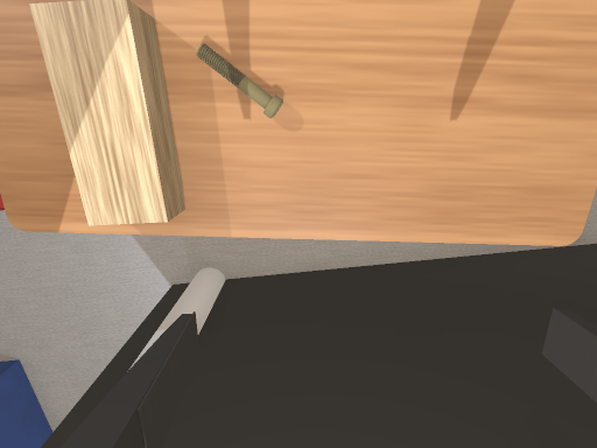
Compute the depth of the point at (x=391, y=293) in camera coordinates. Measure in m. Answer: 0.714 m.
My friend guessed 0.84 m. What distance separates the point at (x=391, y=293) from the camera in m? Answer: 0.714 m.
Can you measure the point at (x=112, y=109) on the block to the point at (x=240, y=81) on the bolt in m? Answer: 0.064 m.
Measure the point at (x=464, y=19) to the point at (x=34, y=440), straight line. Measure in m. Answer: 1.476 m.
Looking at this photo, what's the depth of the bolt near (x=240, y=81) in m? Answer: 0.162 m.
